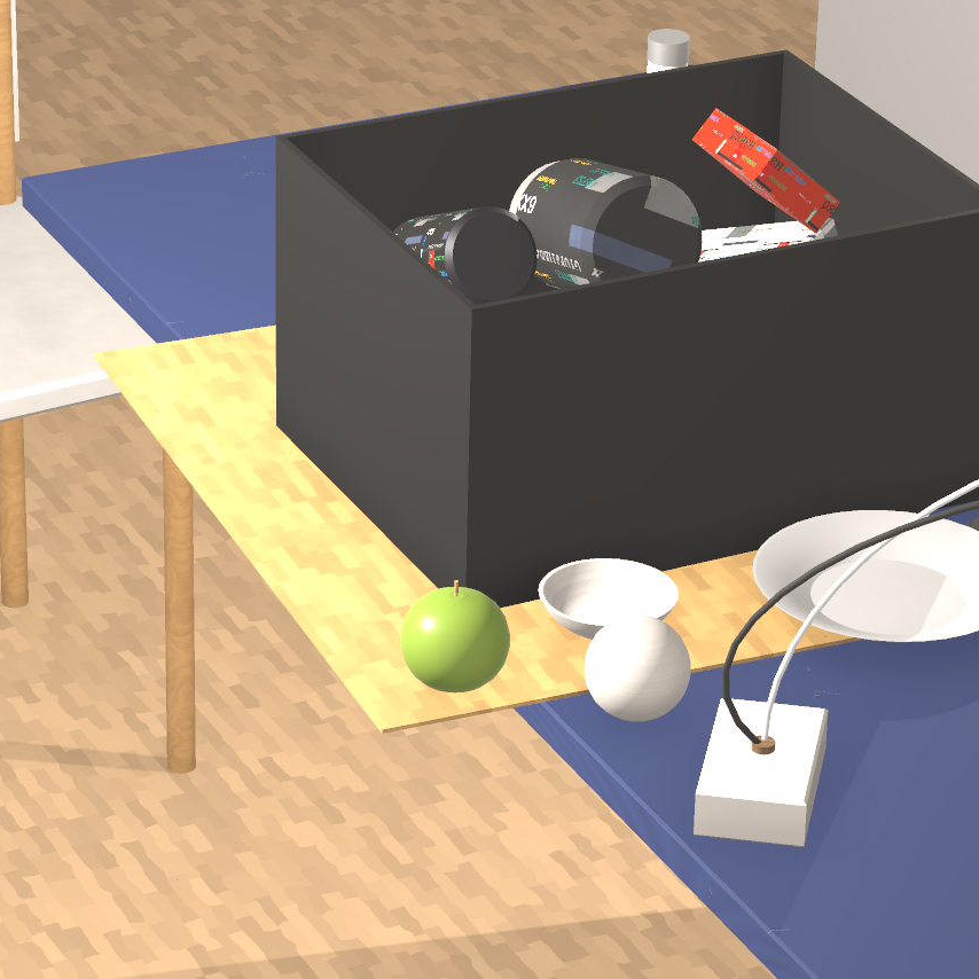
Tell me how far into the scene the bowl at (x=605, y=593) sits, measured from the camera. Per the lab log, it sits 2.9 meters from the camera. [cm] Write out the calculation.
Depth ≈ 290.0 cm (given)
No estimate is needed, so the answer is 290.0 cm.
